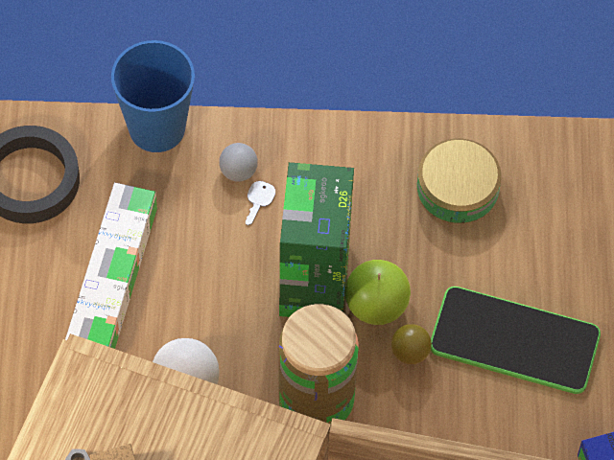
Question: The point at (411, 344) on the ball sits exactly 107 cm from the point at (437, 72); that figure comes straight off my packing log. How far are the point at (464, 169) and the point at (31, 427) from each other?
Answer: Around 57 cm.

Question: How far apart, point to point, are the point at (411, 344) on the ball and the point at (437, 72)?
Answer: 107 cm.

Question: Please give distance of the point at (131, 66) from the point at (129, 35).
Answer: Around 95 cm.

